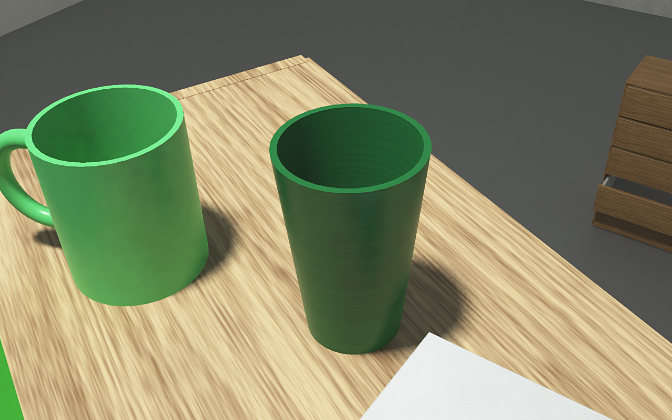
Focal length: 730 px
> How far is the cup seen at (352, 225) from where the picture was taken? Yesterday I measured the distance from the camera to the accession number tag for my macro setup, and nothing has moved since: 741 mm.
It's 279 mm away.
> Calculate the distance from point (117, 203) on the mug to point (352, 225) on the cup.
It's about 115 mm.
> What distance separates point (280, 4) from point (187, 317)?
It's about 3741 mm.
